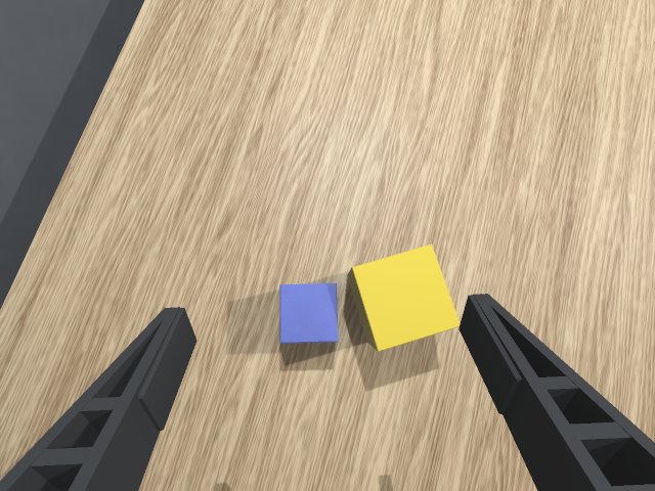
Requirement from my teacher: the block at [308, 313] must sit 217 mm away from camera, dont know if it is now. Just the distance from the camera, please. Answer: 211 mm.
